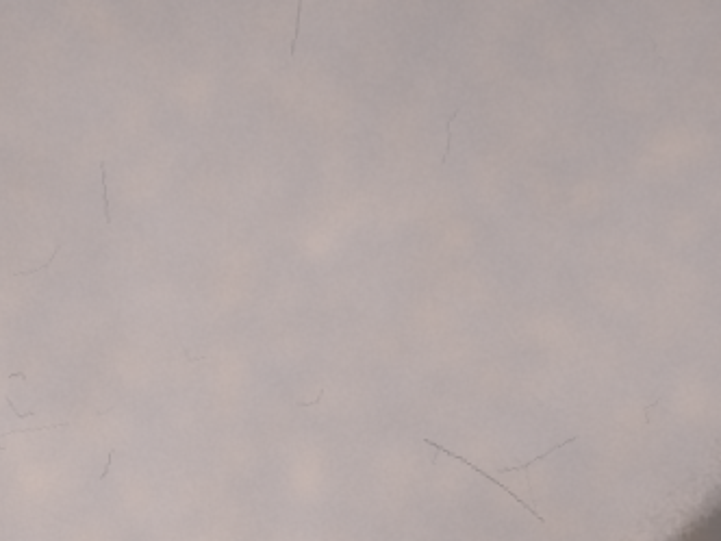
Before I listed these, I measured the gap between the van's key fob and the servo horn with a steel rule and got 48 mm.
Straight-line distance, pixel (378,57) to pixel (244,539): 85 mm.
